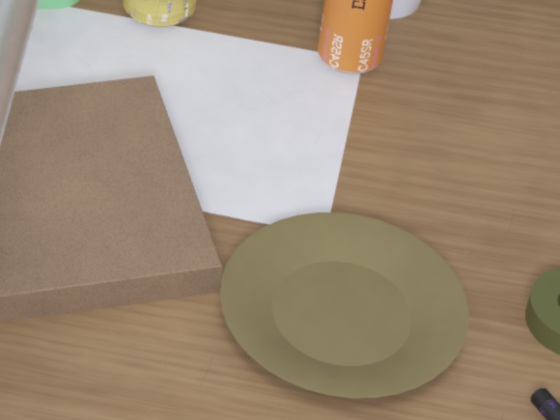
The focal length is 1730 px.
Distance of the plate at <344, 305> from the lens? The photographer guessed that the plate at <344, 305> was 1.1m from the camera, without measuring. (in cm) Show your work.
True size ≈ 17.0 cm
Opposite edges: (221, 305), (467, 305)
Size in the image = 467 - 221 = 246 px
Depth = focal length * true size / size in the image = 1730 * 17.0 / 246 = 119.6 cm
